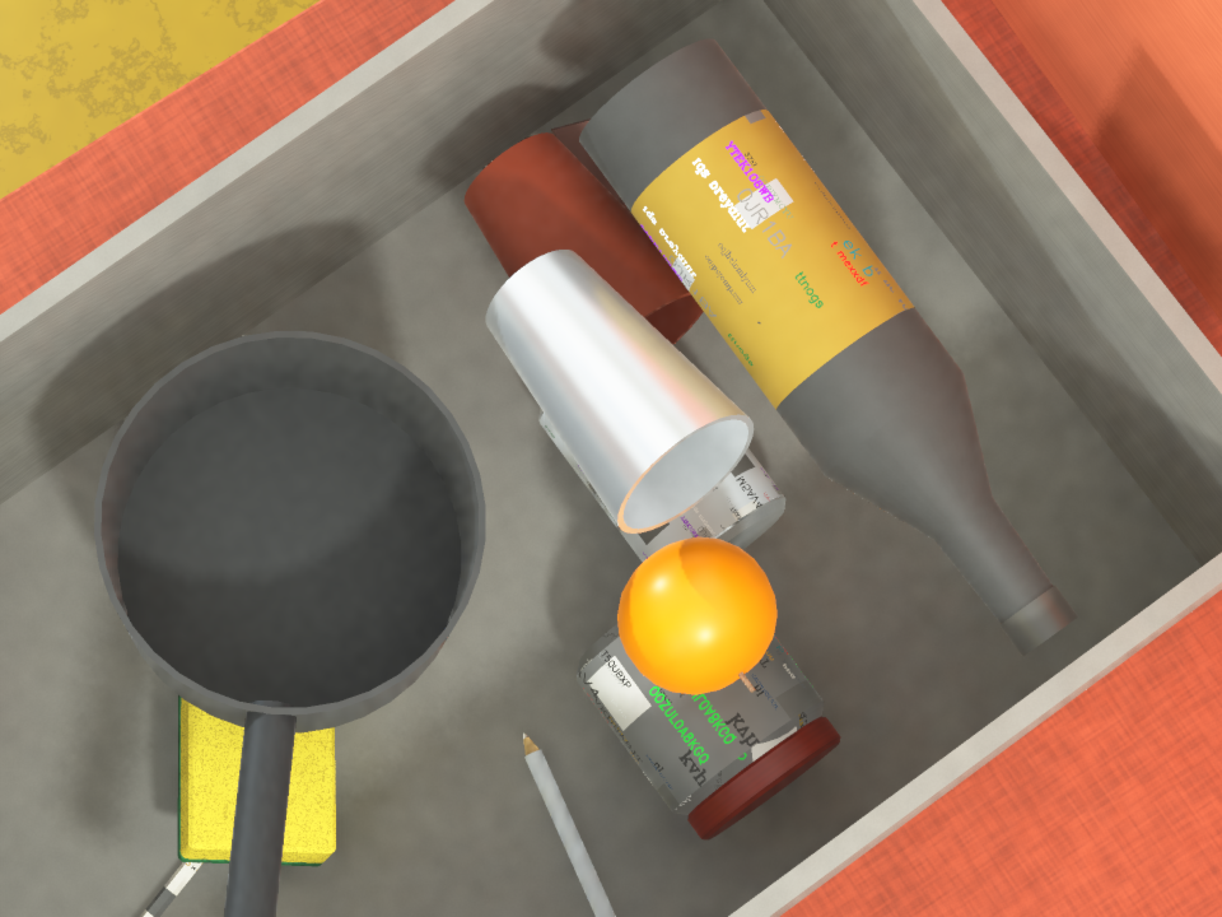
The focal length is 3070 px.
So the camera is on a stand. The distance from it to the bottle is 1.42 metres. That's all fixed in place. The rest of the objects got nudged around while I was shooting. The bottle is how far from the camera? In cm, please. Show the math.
Distance = 142.0 cm (as stated)
No estimate is needed, so the answer is 142.0 cm.
